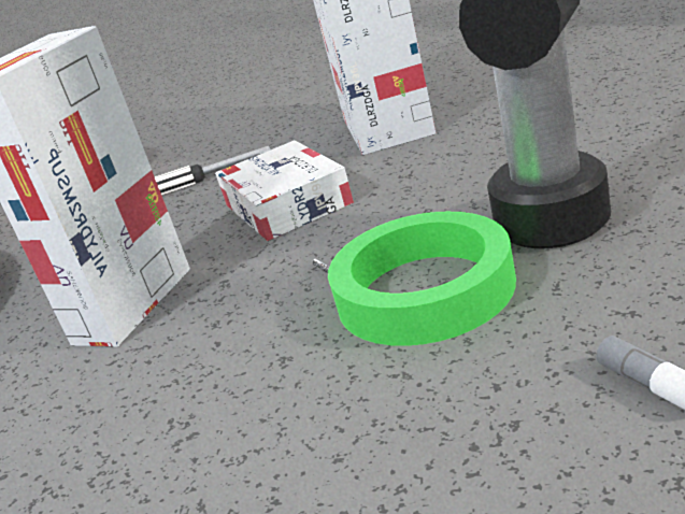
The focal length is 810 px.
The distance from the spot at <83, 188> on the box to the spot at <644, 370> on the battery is 0.317 m.
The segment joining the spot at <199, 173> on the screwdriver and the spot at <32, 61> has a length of 0.266 m.
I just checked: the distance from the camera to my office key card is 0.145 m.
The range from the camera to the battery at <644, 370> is 0.343 m.
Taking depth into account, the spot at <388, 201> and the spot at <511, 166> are 0.126 m apart.
